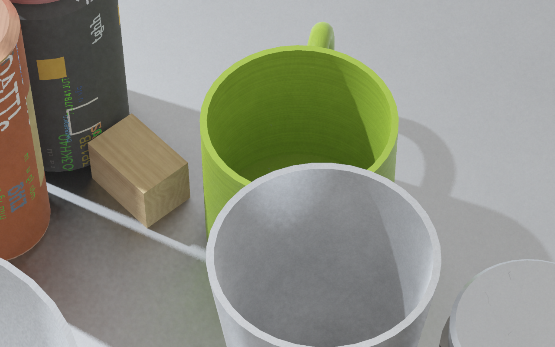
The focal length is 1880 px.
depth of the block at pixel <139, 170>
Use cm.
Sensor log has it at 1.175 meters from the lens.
Along the camera's viewing axis, the block at pixel <139, 170> is 117.5 cm out.
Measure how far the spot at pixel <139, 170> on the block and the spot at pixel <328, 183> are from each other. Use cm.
The straight-line distance between the spot at pixel <139, 170> on the block and the spot at pixel <328, 183> is 18.6 cm.
